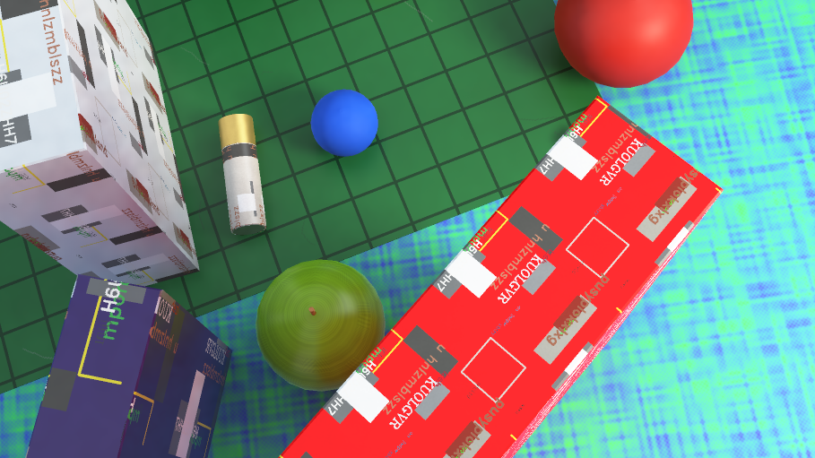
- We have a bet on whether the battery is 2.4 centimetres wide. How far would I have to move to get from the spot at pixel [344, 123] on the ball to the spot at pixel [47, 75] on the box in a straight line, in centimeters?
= 21.5
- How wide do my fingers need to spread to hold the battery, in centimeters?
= 2.1
